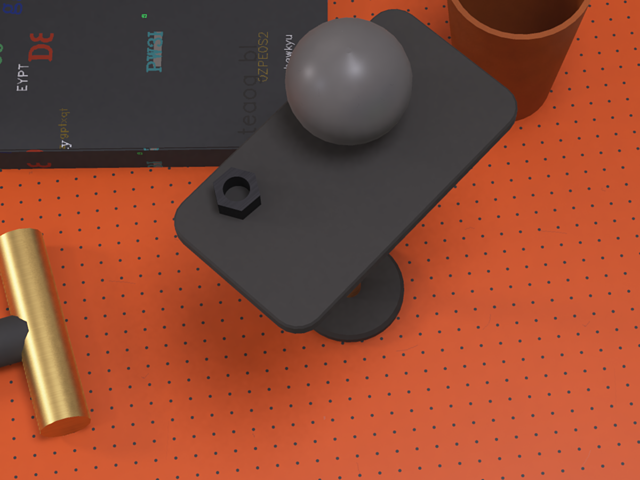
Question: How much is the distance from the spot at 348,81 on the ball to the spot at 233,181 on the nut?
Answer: 75 mm.

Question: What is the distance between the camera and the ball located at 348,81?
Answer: 746 mm.

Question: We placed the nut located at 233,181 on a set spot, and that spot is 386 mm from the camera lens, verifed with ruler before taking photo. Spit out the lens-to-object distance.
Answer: 386 mm.

